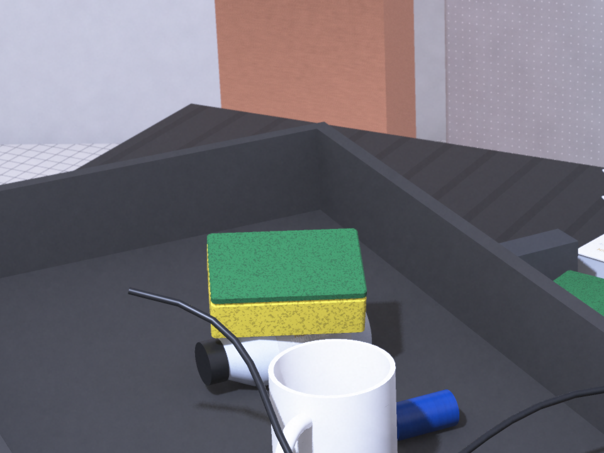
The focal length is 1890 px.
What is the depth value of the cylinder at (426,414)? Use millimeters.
1209 millimetres from the camera.
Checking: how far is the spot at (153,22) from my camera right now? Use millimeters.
Depth: 3680 millimetres.
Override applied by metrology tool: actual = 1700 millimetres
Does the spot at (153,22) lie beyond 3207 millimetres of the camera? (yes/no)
No.
